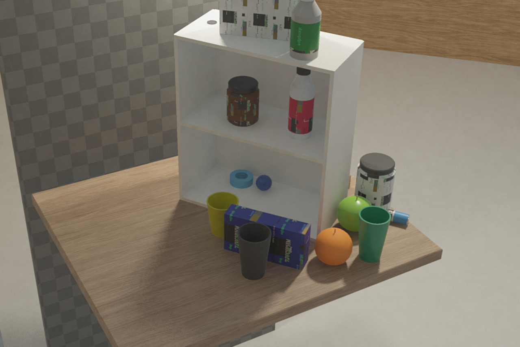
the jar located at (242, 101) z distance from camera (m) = 1.68
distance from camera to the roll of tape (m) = 1.92
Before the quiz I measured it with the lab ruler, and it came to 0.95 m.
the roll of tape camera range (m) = 0.95
